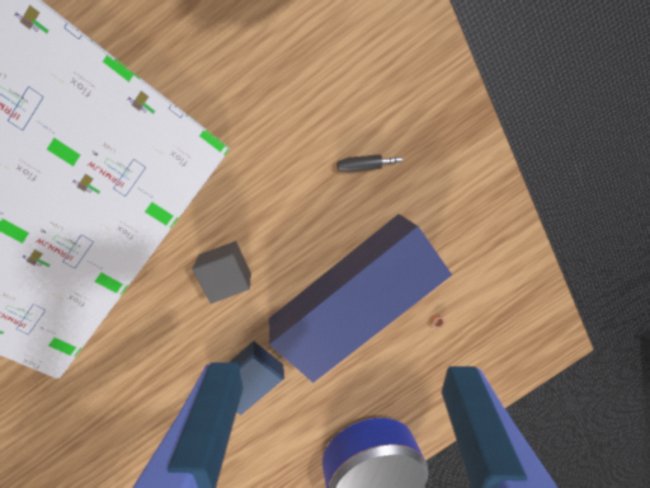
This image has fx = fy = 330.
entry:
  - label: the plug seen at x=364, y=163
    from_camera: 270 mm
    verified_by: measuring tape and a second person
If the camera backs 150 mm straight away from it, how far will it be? That comes to 420 mm.
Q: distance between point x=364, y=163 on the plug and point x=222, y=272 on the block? 144 mm
